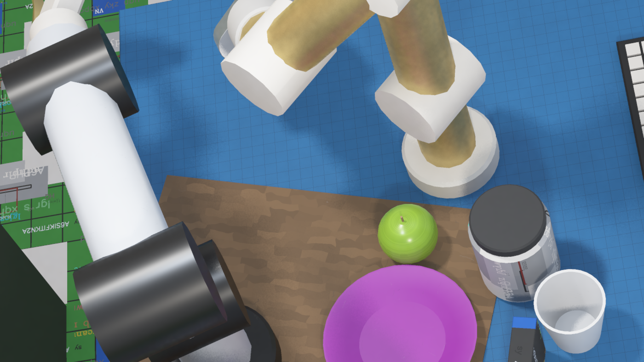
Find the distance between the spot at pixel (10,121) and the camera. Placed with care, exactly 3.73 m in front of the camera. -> 3.73 m
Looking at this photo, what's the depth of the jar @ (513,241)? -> 2.17 m
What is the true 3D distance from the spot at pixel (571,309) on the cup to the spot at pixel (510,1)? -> 0.48 m
